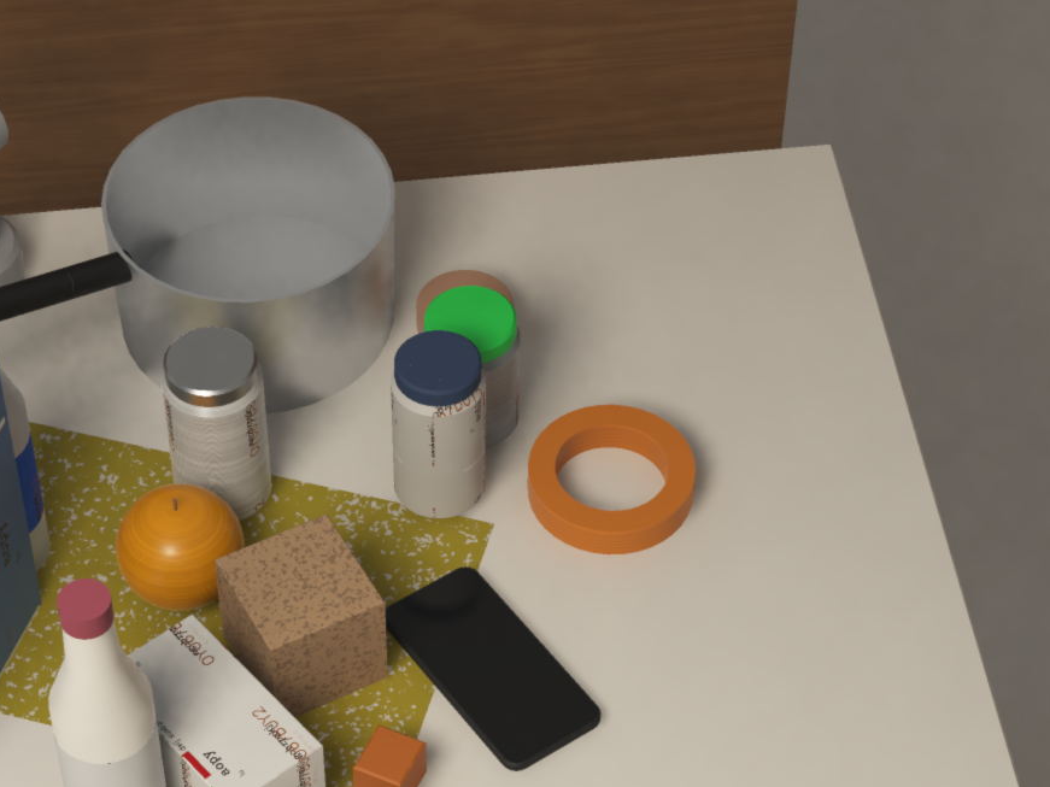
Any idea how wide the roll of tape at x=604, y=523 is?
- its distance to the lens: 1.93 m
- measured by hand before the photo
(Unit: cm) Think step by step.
Depth ≈ 193.0 cm (as stated)
Opposite edges: (528, 479), (693, 479)
Size in the image = 693 - 528 = 165 px
Focal length ≈ 2900 px
Actual size = depth * size in the image / focal length = 193.0 * 165 / 2900 = 11.0 cm
